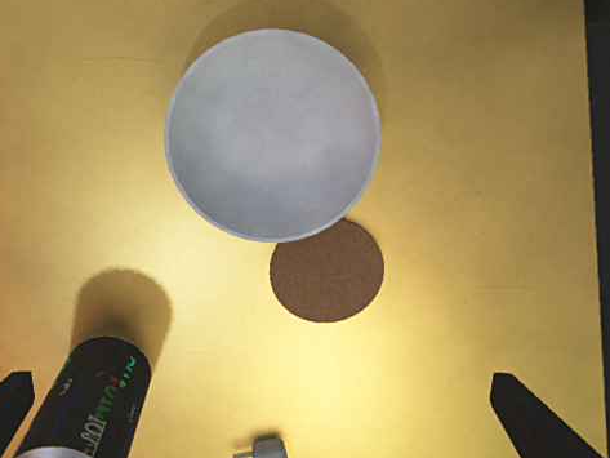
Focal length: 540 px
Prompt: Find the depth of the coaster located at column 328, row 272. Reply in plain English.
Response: The range from the camera to the coaster located at column 328, row 272 is 40.7 centimeters.

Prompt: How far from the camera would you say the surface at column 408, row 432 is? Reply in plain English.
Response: Measured from the camera, the surface at column 408, row 432 is 47.3 centimeters away.

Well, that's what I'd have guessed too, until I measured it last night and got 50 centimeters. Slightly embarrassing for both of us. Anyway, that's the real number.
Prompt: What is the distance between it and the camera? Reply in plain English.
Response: The camera sees the surface at column 408, row 432 at a depth of 50 centimeters.

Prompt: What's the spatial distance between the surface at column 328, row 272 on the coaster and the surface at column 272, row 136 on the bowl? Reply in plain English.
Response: Measured point to point, the surface at column 328, row 272 on the coaster and the surface at column 272, row 136 on the bowl are 11.7 centimeters apart.

